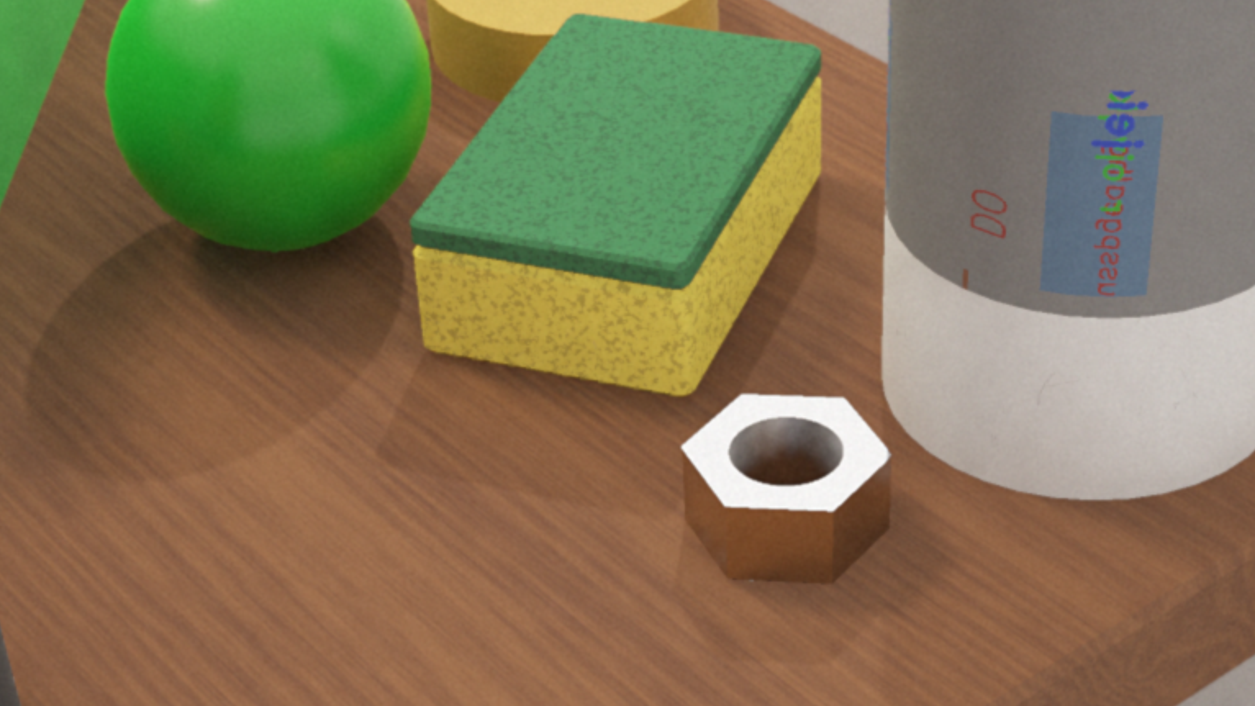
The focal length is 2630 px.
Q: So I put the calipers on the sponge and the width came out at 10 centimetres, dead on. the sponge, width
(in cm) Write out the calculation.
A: True size ~ 10.0 cm (as stated)
So the width is 10.0 cm.
